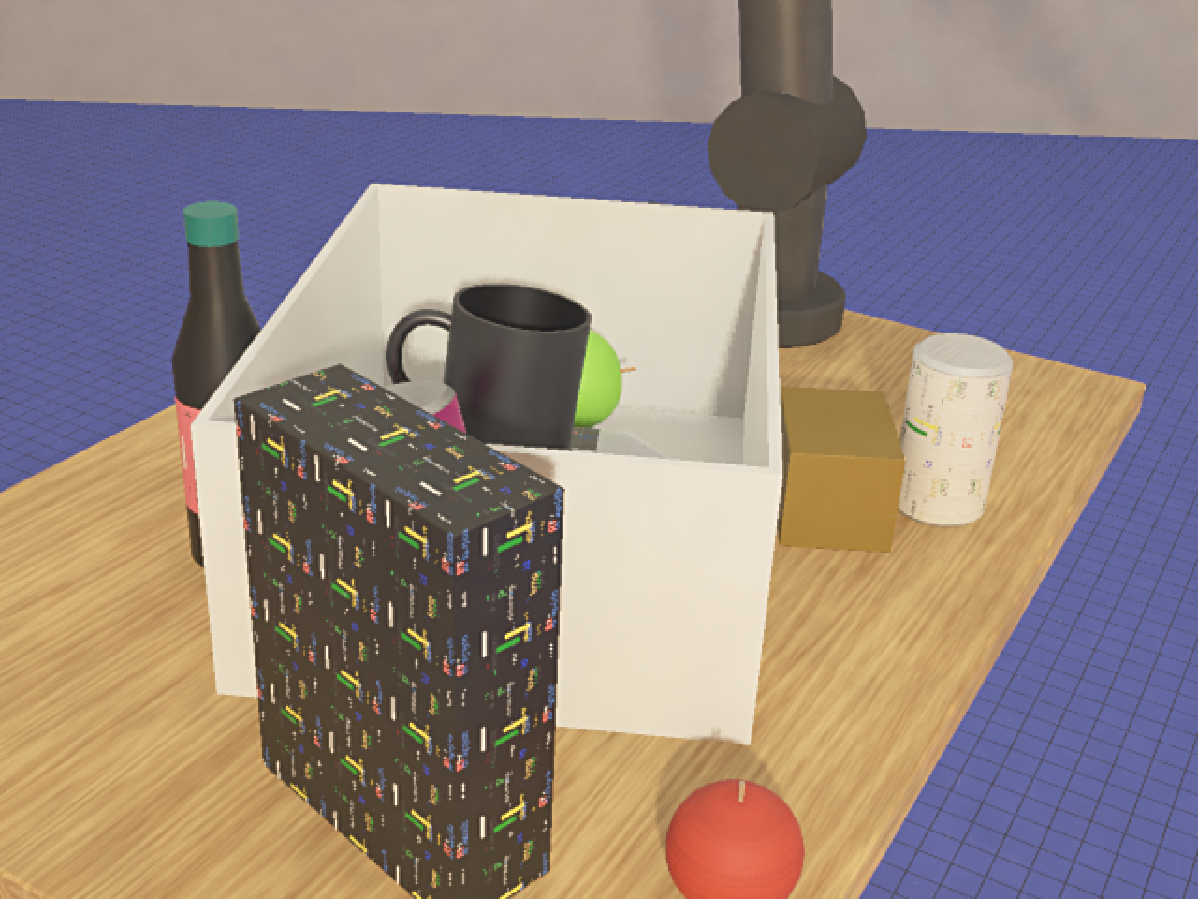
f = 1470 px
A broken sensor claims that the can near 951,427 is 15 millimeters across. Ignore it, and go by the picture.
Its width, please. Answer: around 62 millimeters
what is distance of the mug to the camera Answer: around 860 millimeters
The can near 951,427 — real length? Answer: around 131 millimeters
